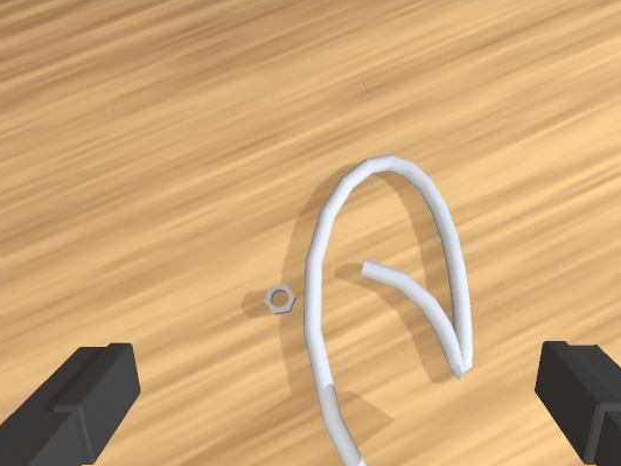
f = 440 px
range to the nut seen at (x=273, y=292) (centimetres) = 15.4
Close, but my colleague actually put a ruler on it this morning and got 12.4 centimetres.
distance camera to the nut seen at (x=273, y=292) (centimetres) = 12.4
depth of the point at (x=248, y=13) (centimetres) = 15.8
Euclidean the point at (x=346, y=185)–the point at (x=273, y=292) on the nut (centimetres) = 3.8
